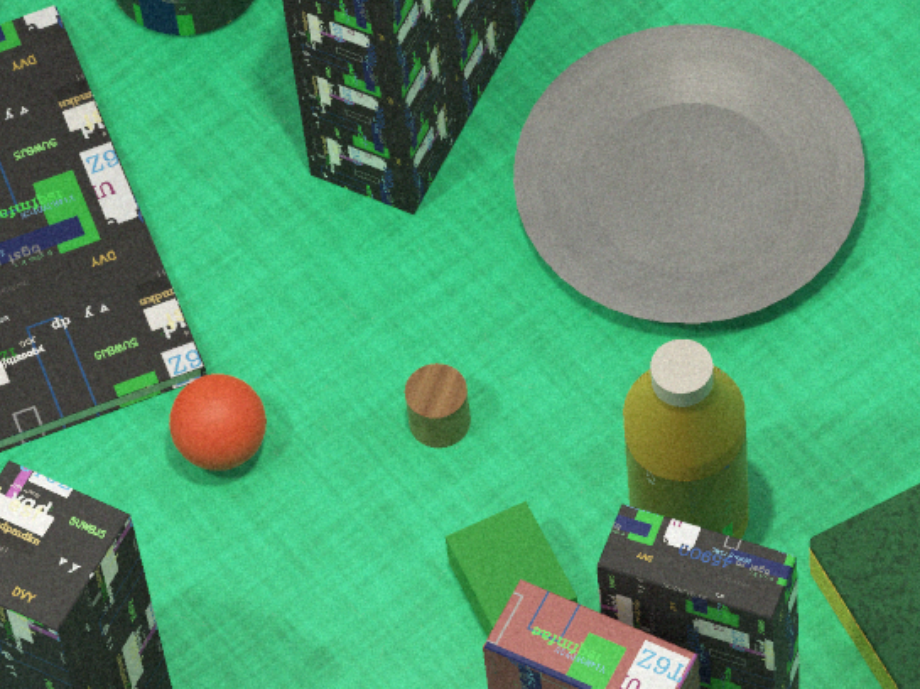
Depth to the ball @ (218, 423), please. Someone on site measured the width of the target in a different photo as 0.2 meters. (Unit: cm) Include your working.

True span: about 4.7 cm
Edges: (184, 455), (250, 389)
Span in the image = sqrt((250 - 184)^2 + (455 - 389)^2) = 93 px
Focal length: about 5440 px
Depth = focal length * true span / span in the image = 5440 * 4.7 / 93 = 274.9 cm
